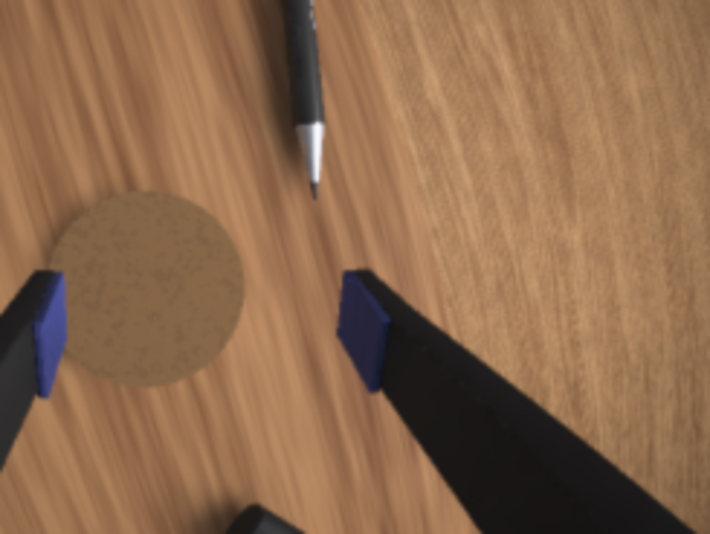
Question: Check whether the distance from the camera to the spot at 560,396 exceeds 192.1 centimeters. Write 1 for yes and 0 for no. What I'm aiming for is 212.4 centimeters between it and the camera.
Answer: 0

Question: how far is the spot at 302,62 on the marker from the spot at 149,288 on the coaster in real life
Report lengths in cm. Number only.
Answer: 13.6

